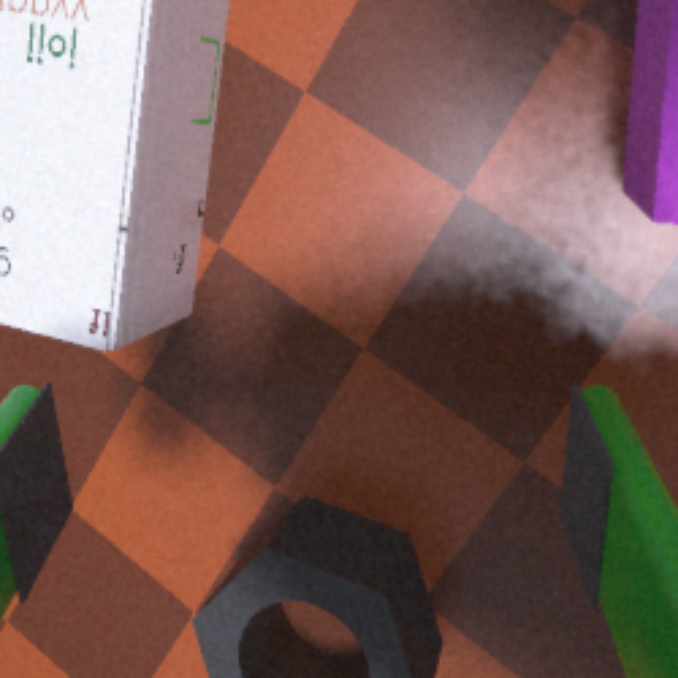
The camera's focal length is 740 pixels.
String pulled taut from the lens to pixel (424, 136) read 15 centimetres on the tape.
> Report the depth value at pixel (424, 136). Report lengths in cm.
15 centimetres
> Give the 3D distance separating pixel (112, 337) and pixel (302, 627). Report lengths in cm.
8.6 centimetres
